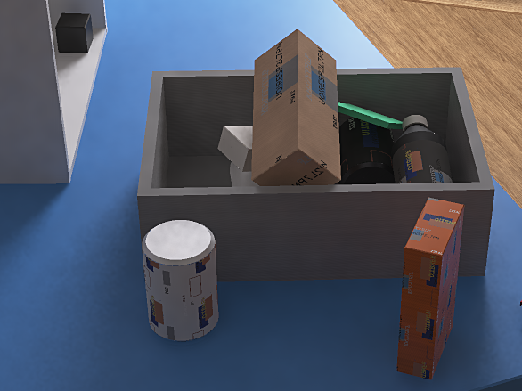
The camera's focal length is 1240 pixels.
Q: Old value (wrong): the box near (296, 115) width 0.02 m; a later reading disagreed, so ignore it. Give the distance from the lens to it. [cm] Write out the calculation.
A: Actual size ≈ 9.6 cm
Edge pixels: (253, 107), (338, 107)
Apparent size = 338 − 253 = 85 px
Distance from the camera = focal length × actual size / apparent size = 1240 × 9.6 / 85 = 140.0 cm
